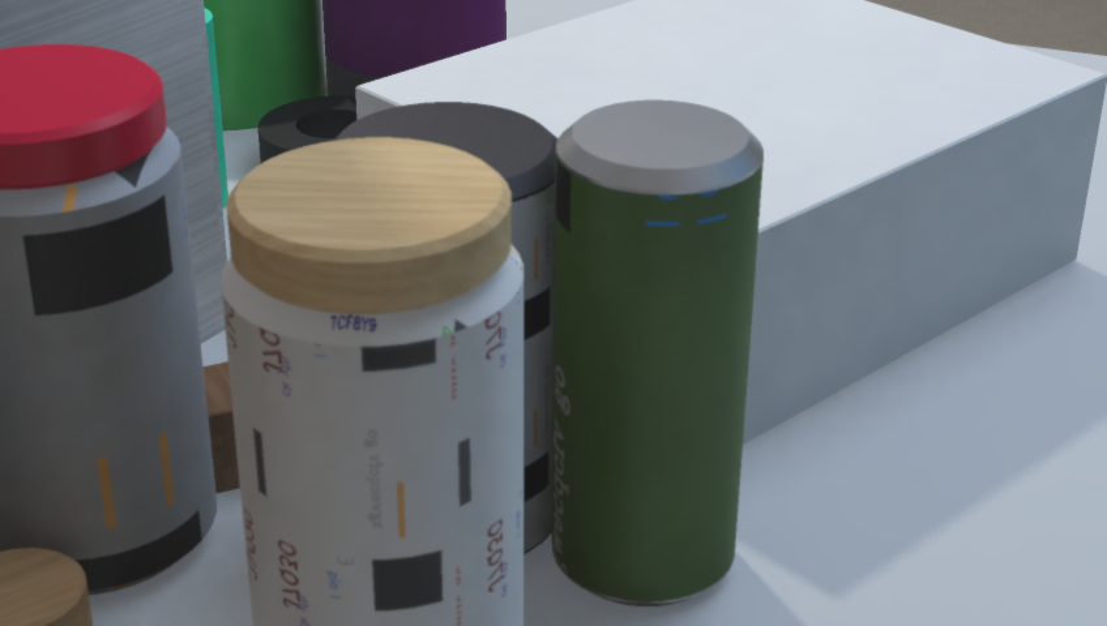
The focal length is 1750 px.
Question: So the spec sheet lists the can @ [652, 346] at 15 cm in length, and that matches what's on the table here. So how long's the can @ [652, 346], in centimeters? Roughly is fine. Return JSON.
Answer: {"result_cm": 15}

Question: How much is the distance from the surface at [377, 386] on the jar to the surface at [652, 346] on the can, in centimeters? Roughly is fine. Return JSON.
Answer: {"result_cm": 11}

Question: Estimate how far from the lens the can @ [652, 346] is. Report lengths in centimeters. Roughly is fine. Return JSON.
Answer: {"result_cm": 48}

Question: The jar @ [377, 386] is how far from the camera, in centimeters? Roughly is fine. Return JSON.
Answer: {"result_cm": 39}

